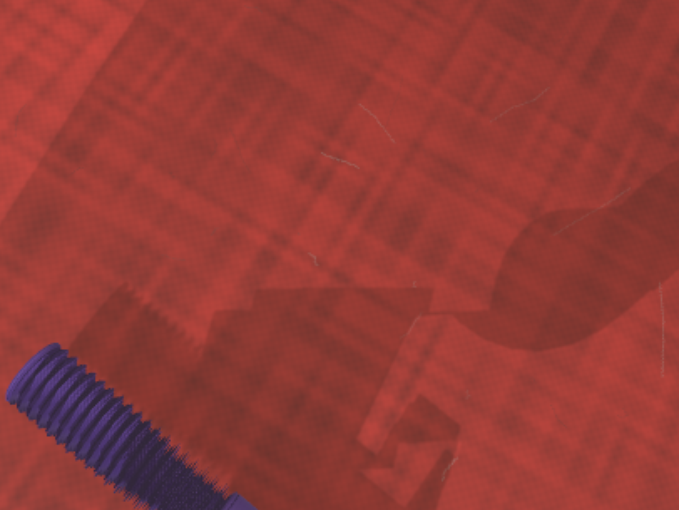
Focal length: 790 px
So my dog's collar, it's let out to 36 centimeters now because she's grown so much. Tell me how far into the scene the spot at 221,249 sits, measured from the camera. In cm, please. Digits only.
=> 19.6
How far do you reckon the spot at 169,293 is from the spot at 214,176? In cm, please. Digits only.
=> 3.4
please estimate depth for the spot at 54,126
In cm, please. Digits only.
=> 19.7
